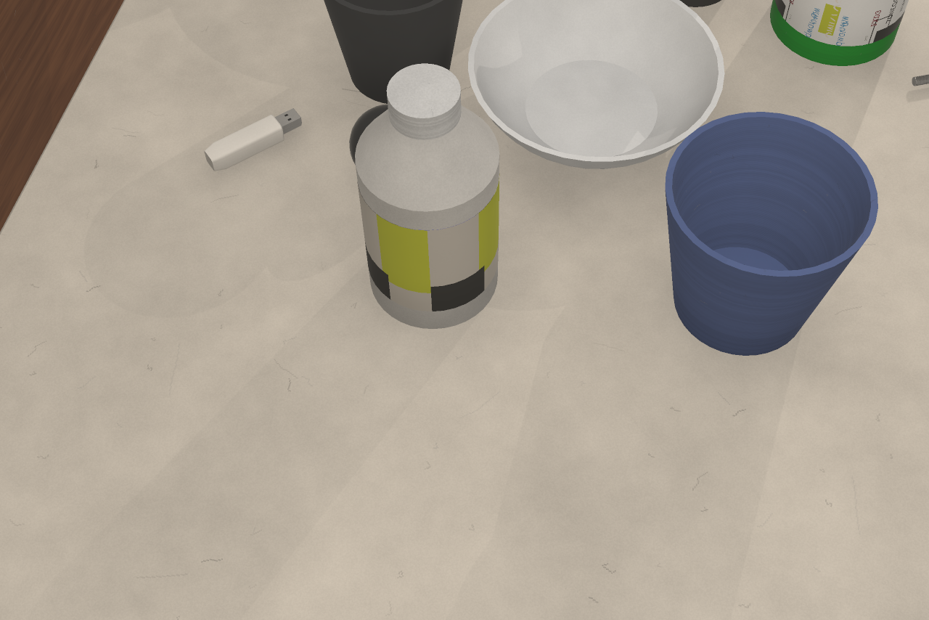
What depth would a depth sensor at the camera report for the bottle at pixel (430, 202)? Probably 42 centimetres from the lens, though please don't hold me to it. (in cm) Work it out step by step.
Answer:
Actual size ~ 6.0 cm
Endpoints: (359, 196), (498, 196)
Size in pixels = 498 - 359 = 139 px
Focal length ~ 1310 px
Depth = focal length * actual size / size in pixels = 1310 * 6.0 / 139 = 56.5 cm
